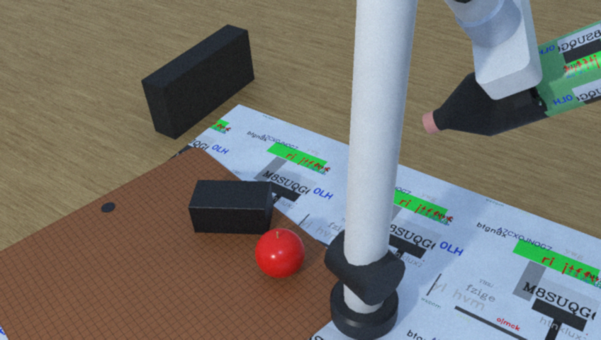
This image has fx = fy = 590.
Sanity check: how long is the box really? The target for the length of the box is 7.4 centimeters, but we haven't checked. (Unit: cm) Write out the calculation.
Depth ≈ 86.1 cm
Edge pixels: (188, 206), (273, 208)
Apparent span = √((273 − 188)² + (208 − 206)²) = 85 px
True span = depth × apparent span / focal length = 86.1 × 85 / 590 = 12.4 cm
